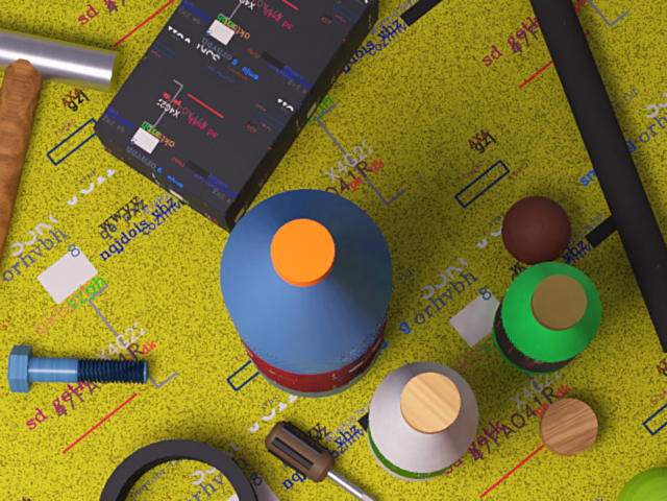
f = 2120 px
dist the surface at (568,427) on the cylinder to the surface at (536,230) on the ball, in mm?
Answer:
120 mm
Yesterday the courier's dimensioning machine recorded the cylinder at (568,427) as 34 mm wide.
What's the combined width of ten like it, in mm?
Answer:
340 mm
